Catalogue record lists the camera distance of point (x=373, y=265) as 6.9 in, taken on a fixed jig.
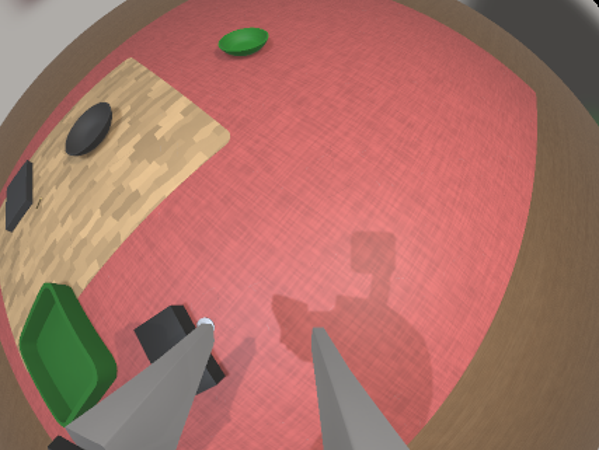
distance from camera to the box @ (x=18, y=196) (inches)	7.2
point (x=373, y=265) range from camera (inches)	6.9
